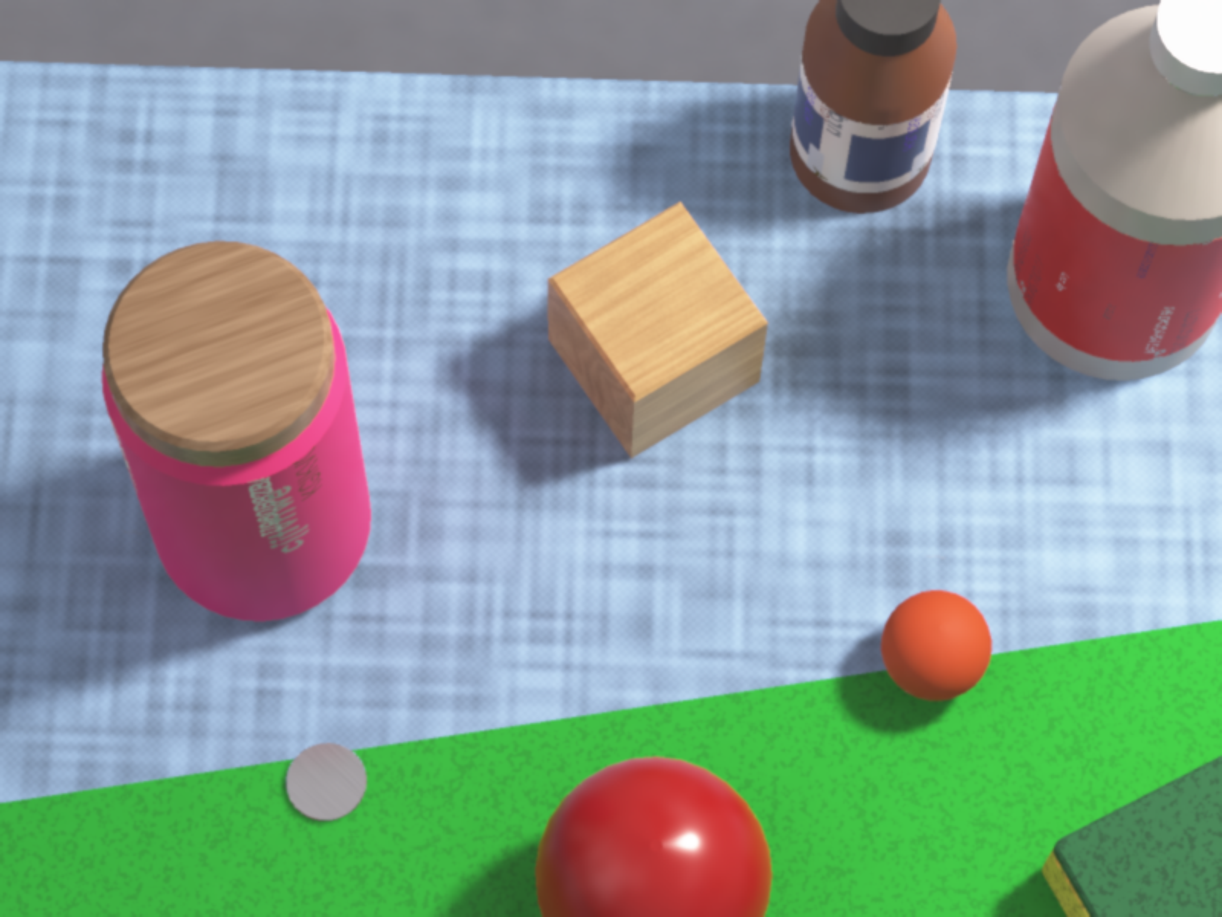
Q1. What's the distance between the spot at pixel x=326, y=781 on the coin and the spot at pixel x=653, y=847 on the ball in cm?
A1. 12

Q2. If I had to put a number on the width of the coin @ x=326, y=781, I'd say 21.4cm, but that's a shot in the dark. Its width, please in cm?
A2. 2.3

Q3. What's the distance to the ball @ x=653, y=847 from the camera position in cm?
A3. 86.4

